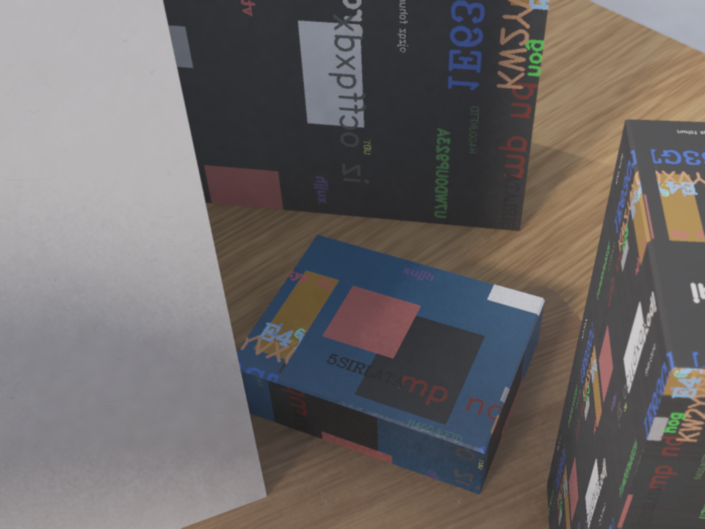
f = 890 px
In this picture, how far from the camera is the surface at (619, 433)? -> 18 centimetres
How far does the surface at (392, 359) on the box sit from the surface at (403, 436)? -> 3 centimetres
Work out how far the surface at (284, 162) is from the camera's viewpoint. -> 37 centimetres
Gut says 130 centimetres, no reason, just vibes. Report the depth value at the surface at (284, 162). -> 37 centimetres
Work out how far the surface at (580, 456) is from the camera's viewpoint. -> 22 centimetres
